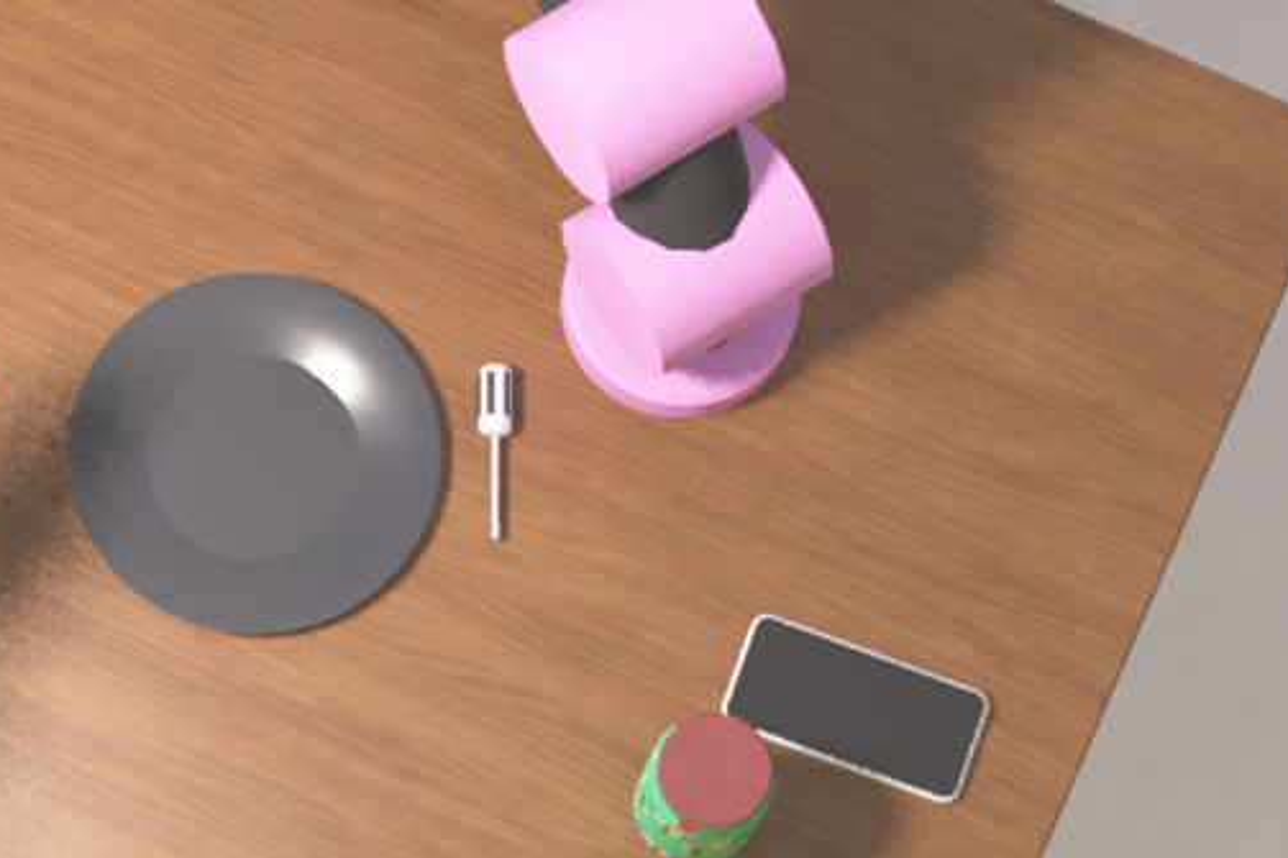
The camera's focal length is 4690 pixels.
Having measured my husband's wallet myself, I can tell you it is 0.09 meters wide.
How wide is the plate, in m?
That'd be about 0.22 meters.
